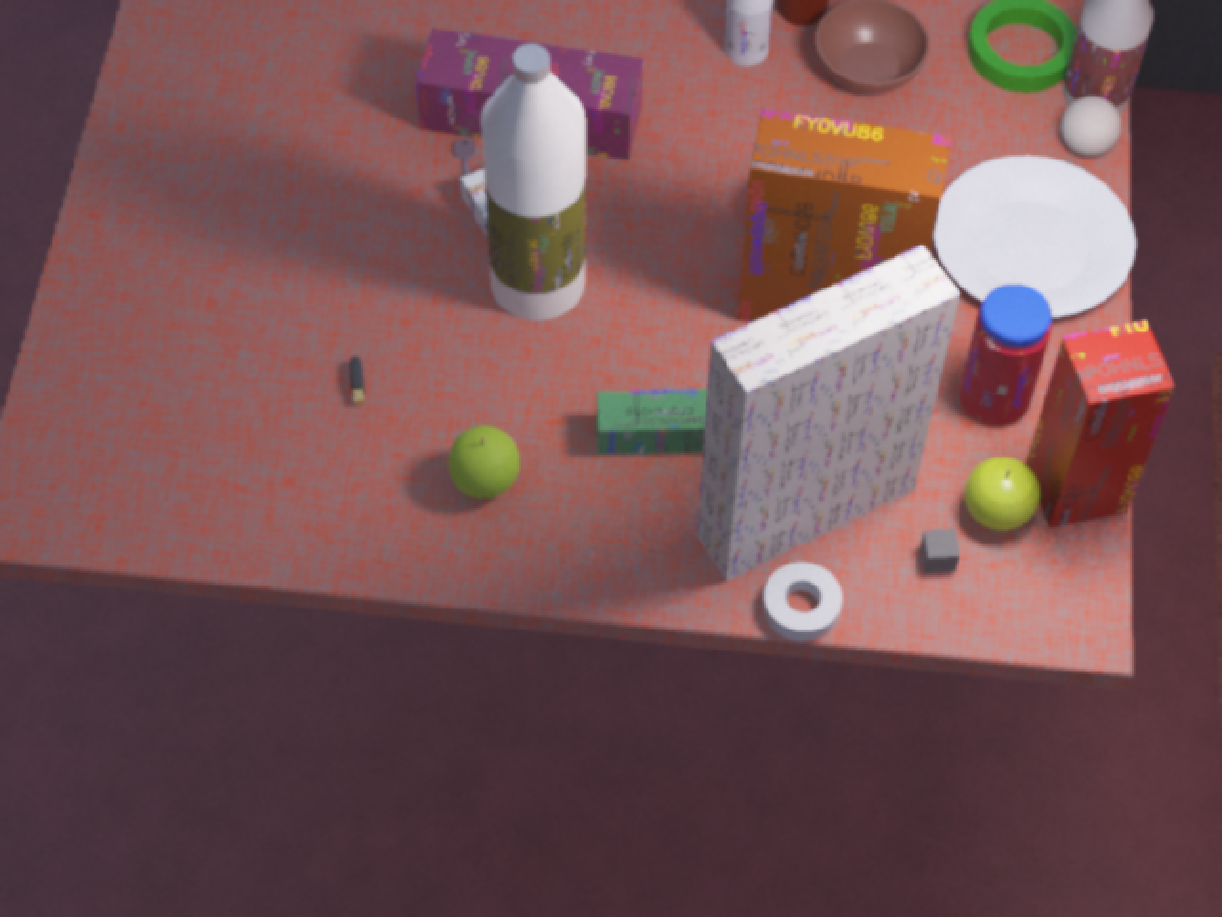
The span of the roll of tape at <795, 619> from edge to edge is 6 cm.
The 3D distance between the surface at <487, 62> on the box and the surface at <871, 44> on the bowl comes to 39 cm.
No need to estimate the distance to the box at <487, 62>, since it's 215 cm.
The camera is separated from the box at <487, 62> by 215 cm.
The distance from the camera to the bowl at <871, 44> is 225 cm.
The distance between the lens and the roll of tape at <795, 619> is 191 cm.
